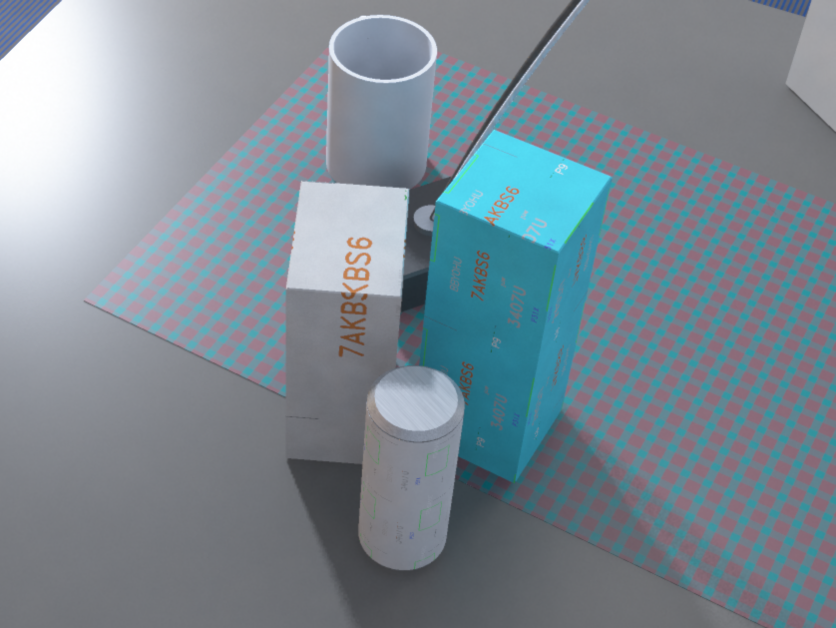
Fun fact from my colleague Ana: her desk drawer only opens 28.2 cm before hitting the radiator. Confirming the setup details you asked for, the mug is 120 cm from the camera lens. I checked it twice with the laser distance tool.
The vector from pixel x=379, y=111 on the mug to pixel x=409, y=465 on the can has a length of 36.8 cm.
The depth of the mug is 120 cm.
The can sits 93.4 cm from the camera.
